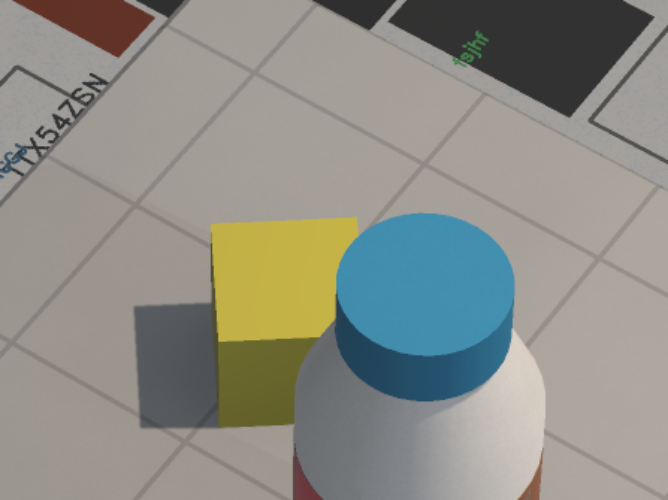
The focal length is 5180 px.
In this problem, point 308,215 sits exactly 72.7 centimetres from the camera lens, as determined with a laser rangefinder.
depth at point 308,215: 72.7 centimetres.
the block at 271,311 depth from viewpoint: 69.2 centimetres.
